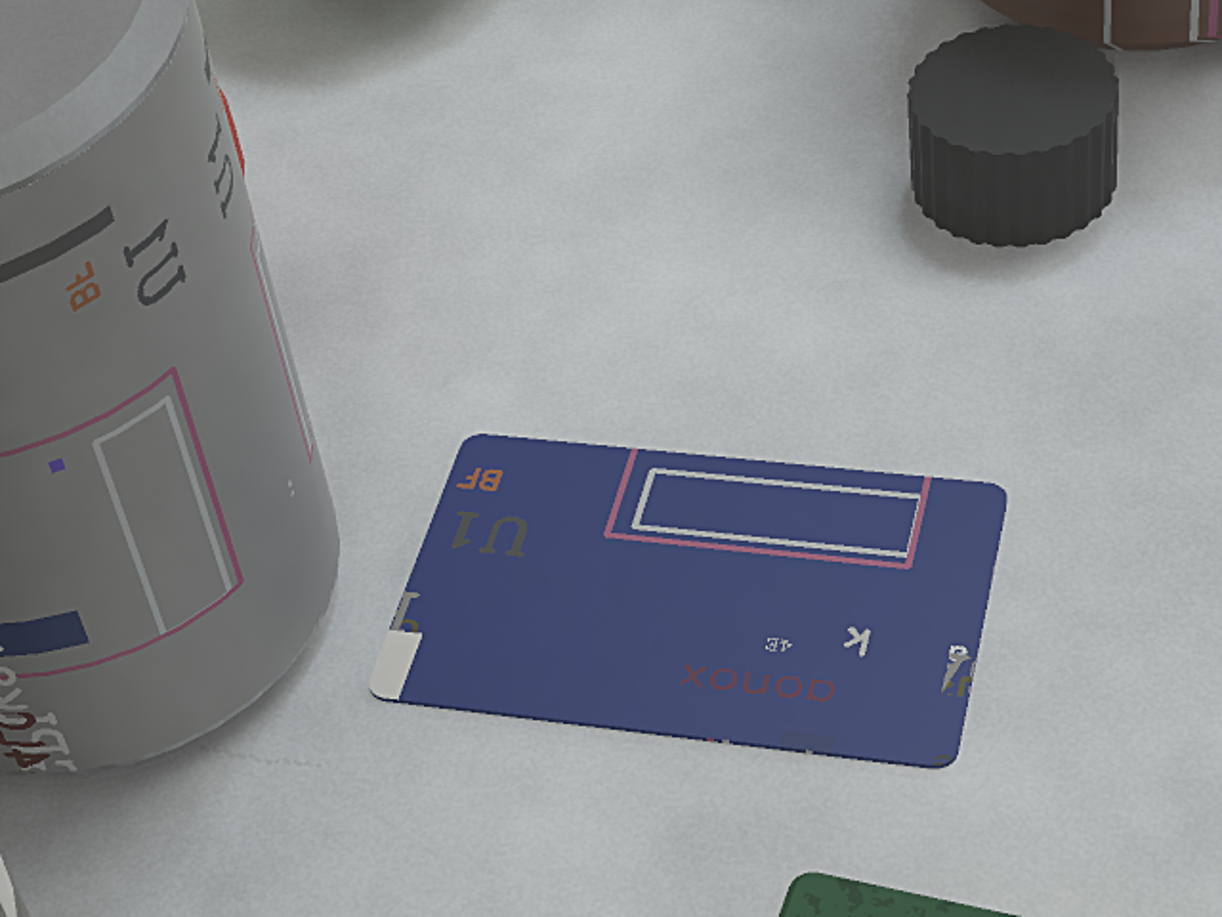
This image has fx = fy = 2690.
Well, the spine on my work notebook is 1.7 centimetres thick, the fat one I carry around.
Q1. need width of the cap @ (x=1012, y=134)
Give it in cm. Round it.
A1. around 3 centimetres

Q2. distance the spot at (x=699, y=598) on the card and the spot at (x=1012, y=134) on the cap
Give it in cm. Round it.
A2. around 10 centimetres

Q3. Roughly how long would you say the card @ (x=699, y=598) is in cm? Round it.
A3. around 9 centimetres

